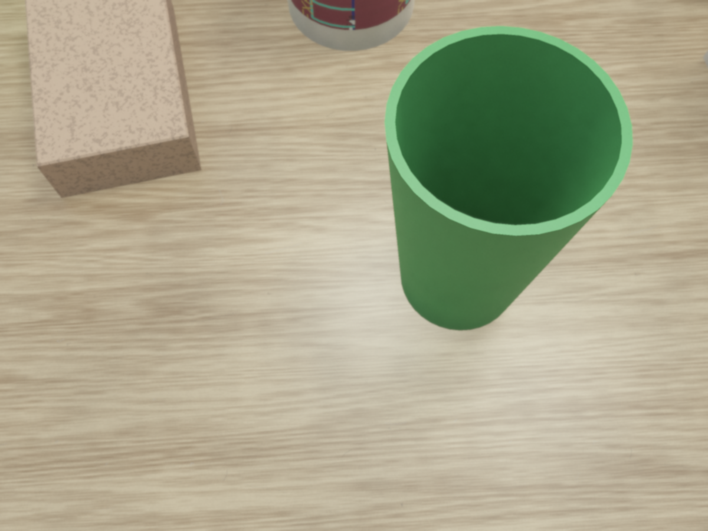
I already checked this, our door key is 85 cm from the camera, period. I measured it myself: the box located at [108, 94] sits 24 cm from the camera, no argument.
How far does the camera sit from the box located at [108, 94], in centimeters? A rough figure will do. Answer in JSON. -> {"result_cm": 24}
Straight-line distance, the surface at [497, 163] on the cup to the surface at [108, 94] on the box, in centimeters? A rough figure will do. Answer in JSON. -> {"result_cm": 13}
